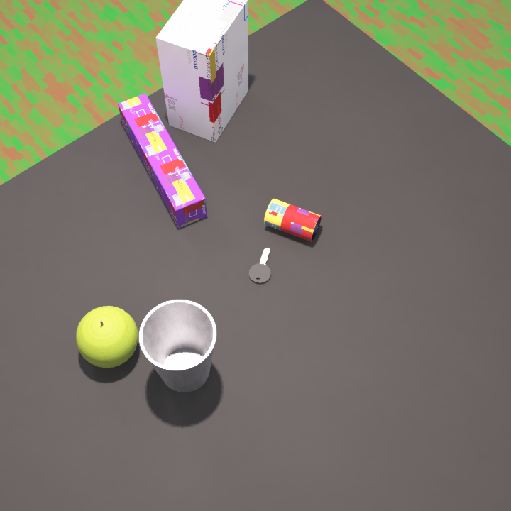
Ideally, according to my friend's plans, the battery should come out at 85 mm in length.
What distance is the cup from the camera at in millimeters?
823 mm.
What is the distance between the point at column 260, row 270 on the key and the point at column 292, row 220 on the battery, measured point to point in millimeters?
It's about 69 mm.
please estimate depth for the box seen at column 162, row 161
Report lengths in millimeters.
It's roughly 917 mm from the lens.
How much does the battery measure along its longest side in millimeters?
Approximately 63 mm.
